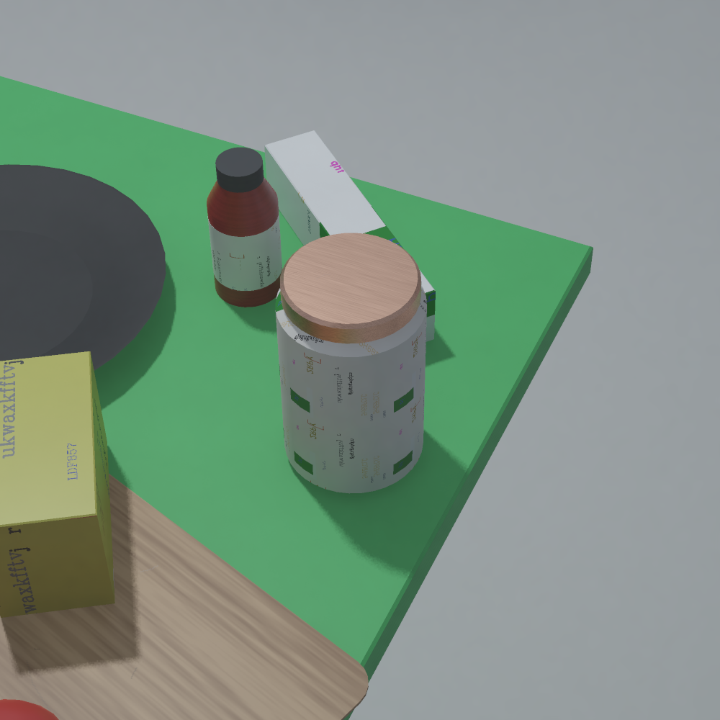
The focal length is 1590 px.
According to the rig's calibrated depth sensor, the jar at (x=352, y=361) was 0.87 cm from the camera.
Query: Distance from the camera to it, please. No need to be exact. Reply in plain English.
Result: About 0.87 meters, going by the photo. Is 0.87 cm a typo?
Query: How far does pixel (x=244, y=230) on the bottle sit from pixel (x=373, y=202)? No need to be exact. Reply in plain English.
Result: It comes to 0.15 meters.
